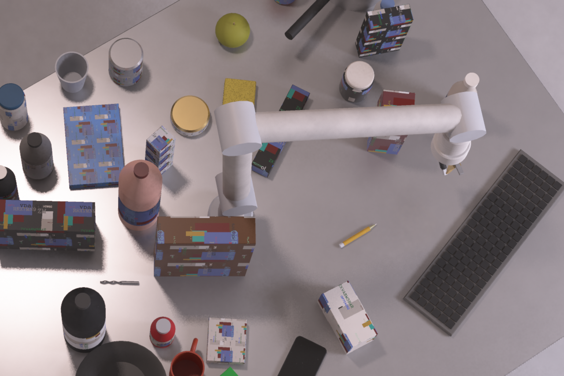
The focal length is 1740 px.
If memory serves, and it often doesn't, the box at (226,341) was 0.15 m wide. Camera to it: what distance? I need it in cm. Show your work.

Actual size ≈ 8.0 cm
Edge pixels: (207, 340), (245, 342)
Size in pixels = √((245 - 207)² + (342 - 340)²) = 38 px
Depth = focal length × actual size / size in pixels = 1740 × 8.0 / 38 = 366.3 cm
